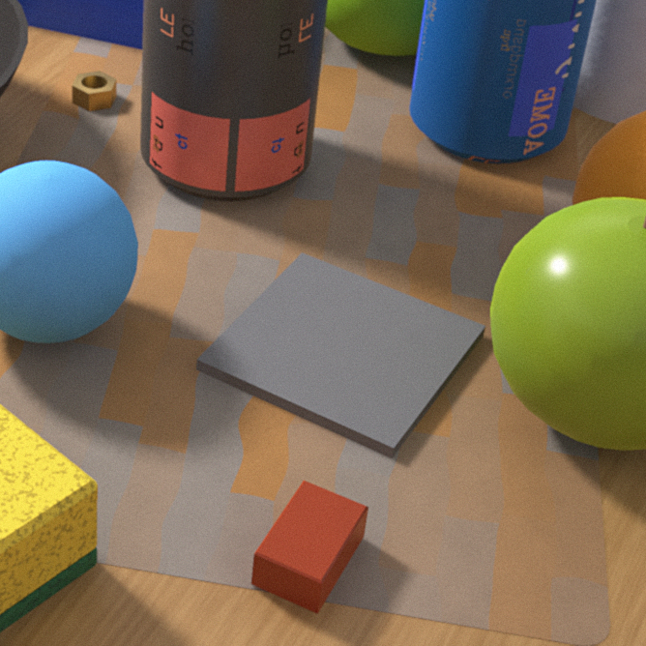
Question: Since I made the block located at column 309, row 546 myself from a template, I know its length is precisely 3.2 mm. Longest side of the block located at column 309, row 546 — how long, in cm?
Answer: Roughly 3.2 cm. The 3.2 mm figure must have the wrong number or unit.

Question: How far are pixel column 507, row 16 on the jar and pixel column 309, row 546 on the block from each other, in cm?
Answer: about 22.2 cm

